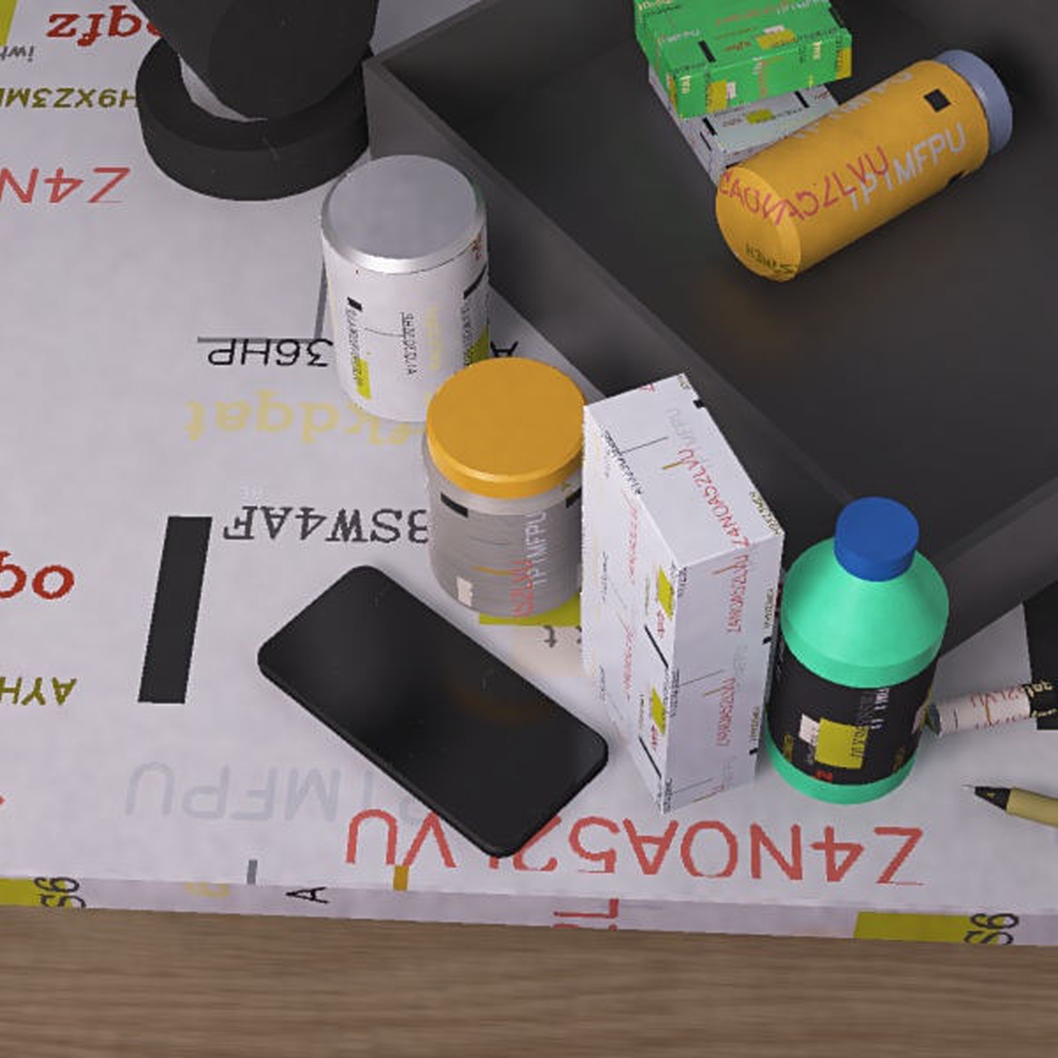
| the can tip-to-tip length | 125mm. |
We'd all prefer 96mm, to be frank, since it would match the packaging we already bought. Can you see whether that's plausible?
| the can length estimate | 125mm. |
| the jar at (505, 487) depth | 952mm. |
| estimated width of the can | 72mm. |
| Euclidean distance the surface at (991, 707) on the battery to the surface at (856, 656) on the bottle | 119mm. |
